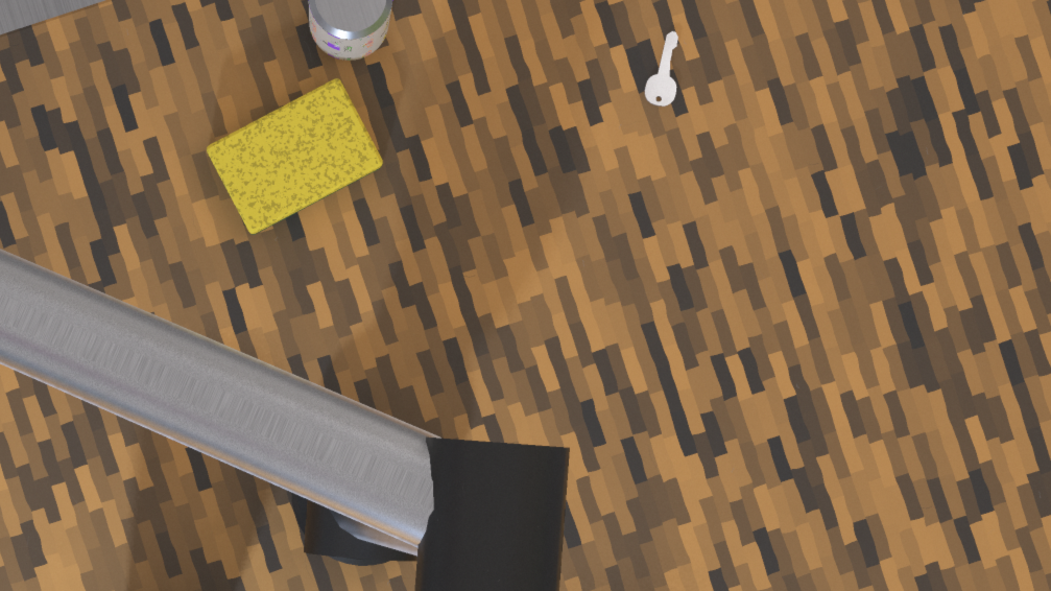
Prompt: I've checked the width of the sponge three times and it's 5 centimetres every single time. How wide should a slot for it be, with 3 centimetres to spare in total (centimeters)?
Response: That would be 8 centimetres.

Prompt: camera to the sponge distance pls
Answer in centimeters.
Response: That's 172 centimetres.

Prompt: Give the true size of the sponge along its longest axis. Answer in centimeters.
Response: 8 centimetres.

